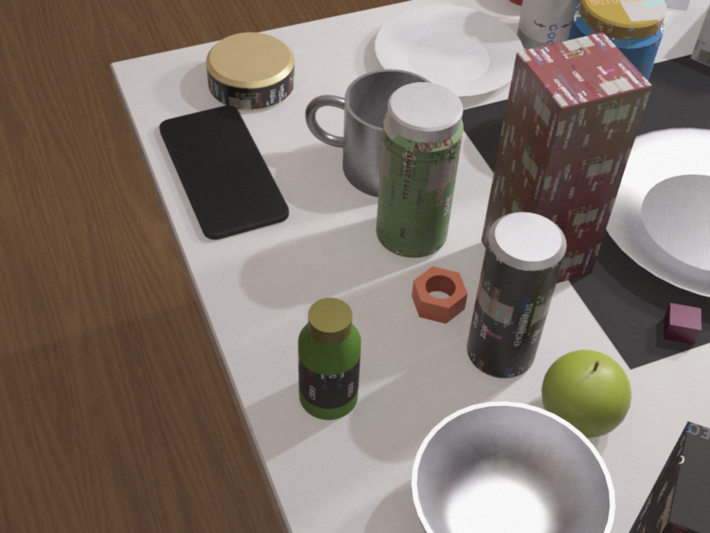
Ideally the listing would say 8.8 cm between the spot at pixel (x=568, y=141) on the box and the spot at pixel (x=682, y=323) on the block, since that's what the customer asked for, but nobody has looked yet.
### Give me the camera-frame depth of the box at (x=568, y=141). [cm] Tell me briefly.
The box at (x=568, y=141) is at a depth of 68.6 cm.

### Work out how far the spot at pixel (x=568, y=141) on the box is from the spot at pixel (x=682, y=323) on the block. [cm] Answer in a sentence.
The distance from the spot at pixel (x=568, y=141) on the box to the spot at pixel (x=682, y=323) on the block is 18.9 cm.

